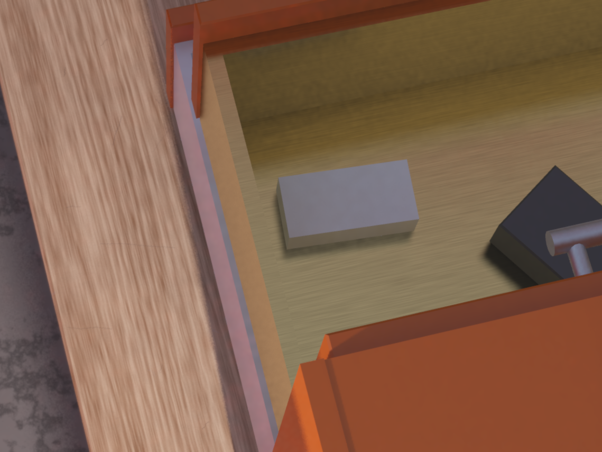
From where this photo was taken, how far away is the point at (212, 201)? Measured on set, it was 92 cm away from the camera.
92 cm
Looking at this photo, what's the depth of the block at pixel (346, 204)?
86 cm
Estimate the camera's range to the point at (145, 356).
99 cm
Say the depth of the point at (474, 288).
87 cm
